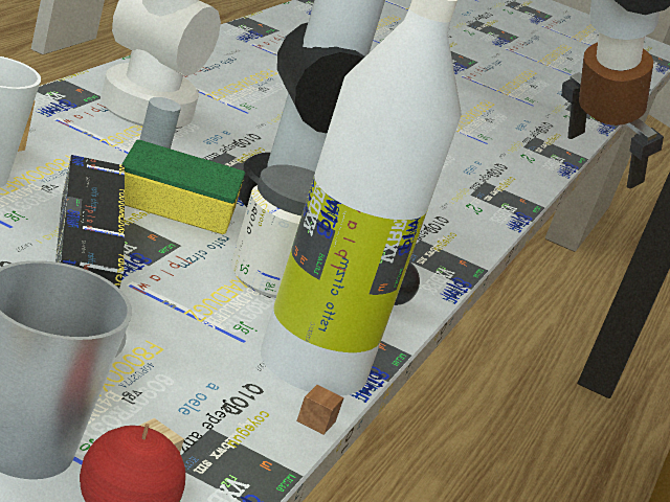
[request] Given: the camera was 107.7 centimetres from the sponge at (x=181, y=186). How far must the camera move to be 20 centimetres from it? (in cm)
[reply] 87.7
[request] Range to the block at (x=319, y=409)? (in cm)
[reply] 87
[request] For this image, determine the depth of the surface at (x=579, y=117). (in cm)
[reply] 123.9
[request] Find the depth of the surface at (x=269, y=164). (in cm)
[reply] 115.5
